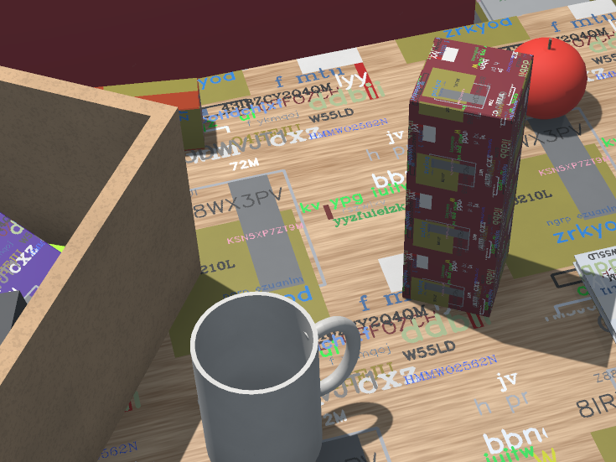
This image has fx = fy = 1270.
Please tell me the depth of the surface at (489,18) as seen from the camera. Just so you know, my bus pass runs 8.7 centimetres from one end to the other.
246.8 centimetres.

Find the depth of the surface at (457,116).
80.1 centimetres.

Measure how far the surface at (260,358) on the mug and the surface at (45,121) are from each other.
22.4 centimetres.

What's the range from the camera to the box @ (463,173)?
83.6 centimetres.

